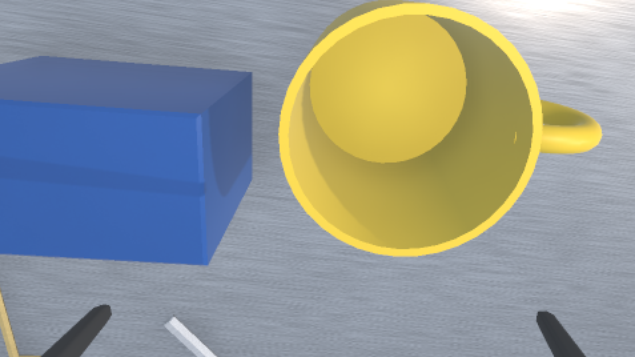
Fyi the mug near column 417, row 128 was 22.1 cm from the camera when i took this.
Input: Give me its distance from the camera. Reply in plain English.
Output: Depth: 22.1 cm.
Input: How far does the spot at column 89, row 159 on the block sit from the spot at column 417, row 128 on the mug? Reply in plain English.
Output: Straight line: 14.2 cm.
